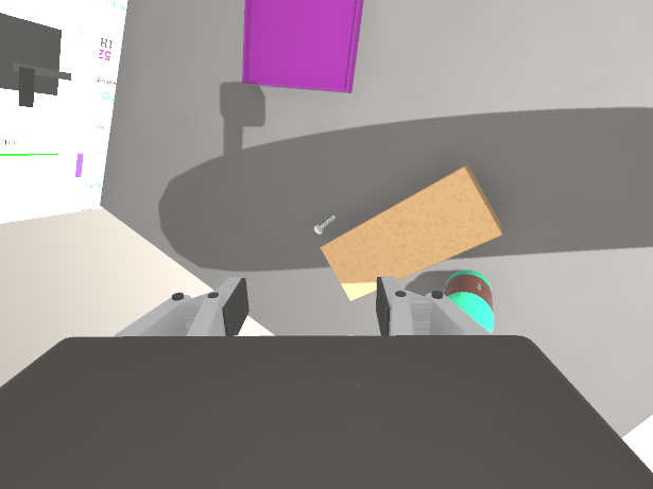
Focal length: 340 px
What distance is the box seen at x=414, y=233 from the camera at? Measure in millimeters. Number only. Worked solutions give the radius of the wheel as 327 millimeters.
326
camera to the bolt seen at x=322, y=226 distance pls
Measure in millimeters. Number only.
429
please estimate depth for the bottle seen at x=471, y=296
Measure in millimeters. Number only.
307
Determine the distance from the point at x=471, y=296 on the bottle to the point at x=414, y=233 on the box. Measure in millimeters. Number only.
78
